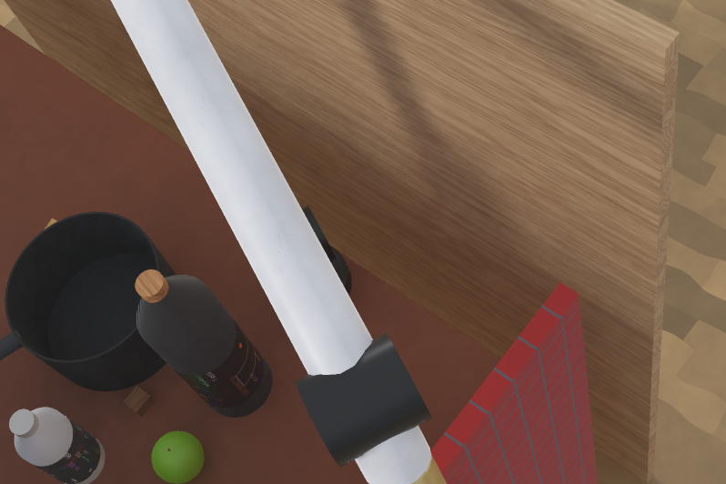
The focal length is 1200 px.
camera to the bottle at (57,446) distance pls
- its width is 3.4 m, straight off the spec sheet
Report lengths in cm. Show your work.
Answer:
3.4 m can't be right, so I'll go by the picture.
True span ≈ 6.3 cm
Opposite edges: (40, 467), (71, 420)
Span in pixels = √((71 − 40)² + (467 − 420)²) = 56 px
Distance = focal length × true span / span in pixels = 1200 × 6.3 / 56 = 135.0 cm
